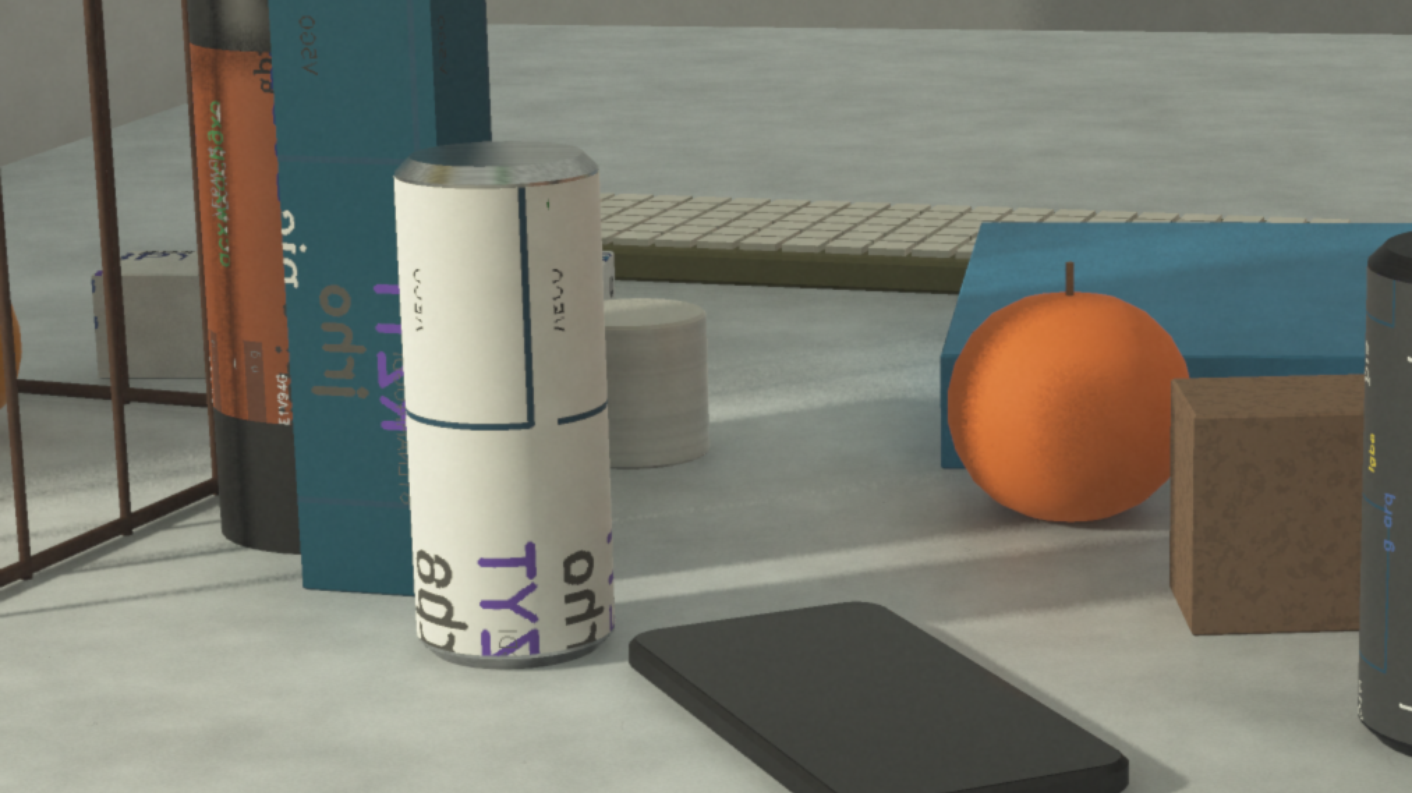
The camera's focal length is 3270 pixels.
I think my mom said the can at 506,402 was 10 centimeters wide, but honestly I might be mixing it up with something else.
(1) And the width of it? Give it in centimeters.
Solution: 5
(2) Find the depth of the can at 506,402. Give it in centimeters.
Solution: 84
